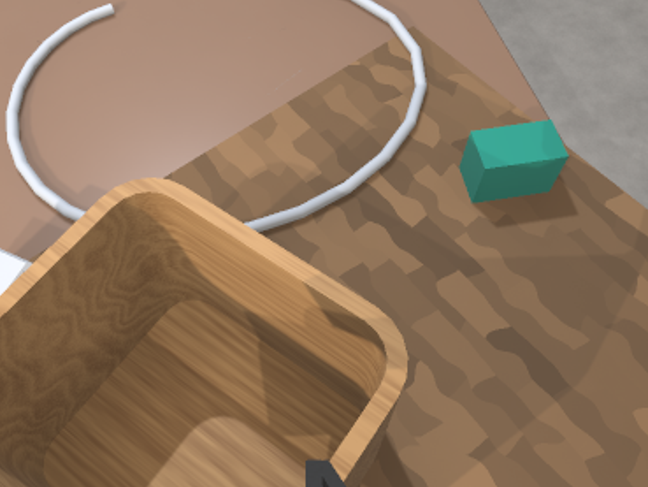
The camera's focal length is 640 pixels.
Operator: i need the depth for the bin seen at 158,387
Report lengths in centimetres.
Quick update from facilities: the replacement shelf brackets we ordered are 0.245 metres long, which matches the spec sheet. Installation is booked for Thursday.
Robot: 25.5 cm
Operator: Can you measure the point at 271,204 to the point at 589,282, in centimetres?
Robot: 14.6 cm
